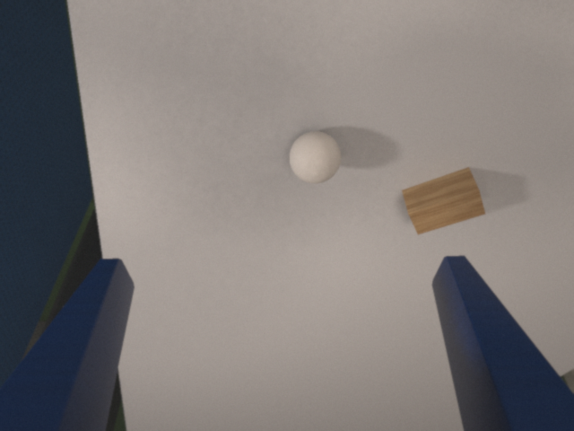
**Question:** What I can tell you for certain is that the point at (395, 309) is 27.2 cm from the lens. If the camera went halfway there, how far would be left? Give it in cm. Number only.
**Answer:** 13.6

